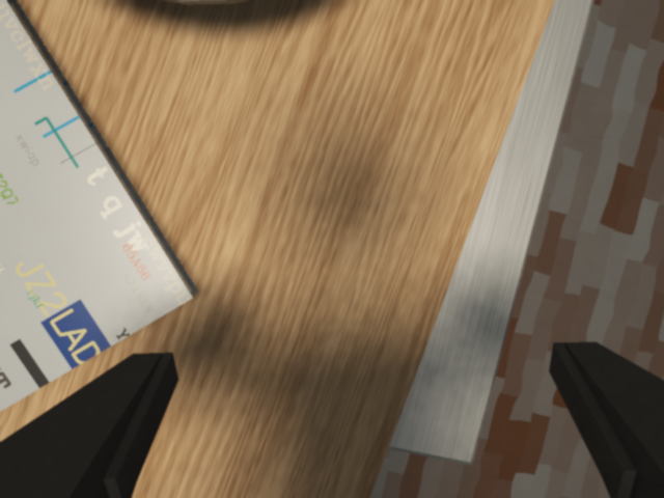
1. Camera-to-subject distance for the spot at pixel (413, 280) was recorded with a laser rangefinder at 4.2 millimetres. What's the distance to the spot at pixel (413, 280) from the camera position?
It looks closer to 229 millimetres, so I'd double-check that 4.2 millimetres.
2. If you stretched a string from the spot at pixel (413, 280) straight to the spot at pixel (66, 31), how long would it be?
164 millimetres
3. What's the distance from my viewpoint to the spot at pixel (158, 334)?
218 millimetres
